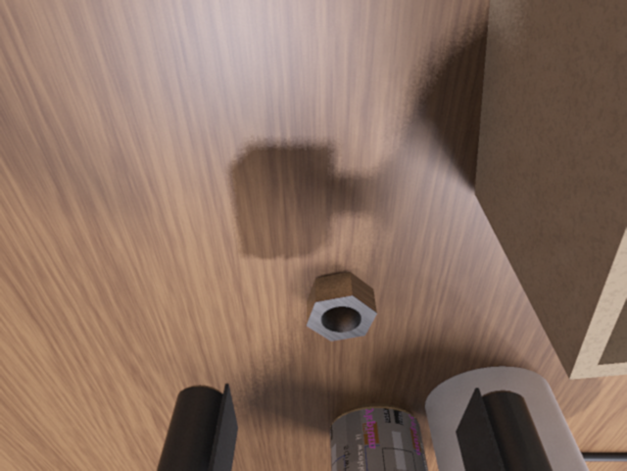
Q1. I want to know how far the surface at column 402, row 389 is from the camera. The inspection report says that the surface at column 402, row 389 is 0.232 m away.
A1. 0.232 m

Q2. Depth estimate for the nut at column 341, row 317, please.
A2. 0.185 m

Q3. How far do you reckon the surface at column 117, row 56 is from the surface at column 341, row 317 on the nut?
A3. 0.127 m

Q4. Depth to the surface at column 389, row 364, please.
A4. 0.217 m

